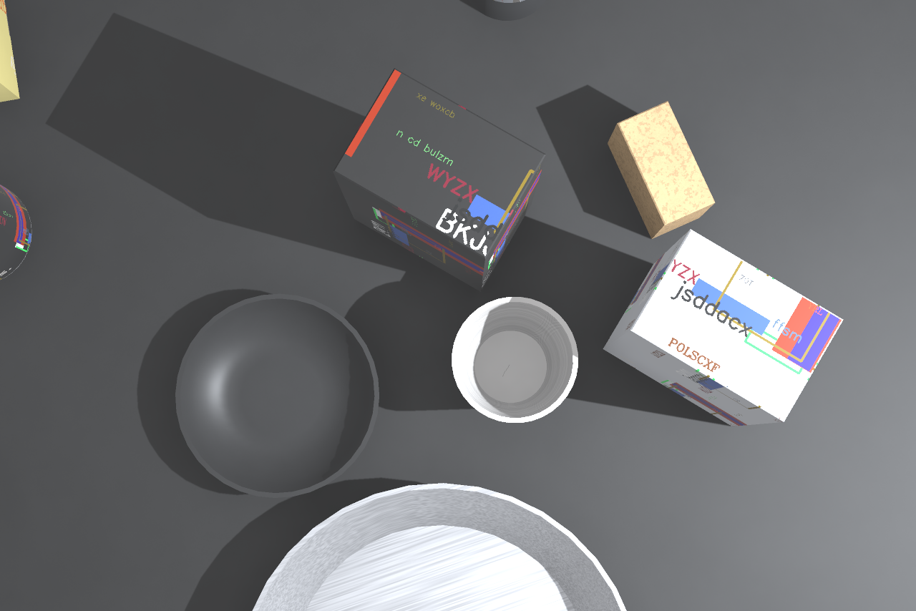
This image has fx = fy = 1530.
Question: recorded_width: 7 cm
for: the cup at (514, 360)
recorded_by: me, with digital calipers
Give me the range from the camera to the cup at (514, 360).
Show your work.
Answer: True size = 7.0 cm (given)
Endpoints: (451, 359), (577, 359)
Apparent size = 577 − 451 = 126 px
Distance from the camera = focal length × true size ÷ apparent size = 1530 × 7.0 ÷ 126 = 85.0 cm
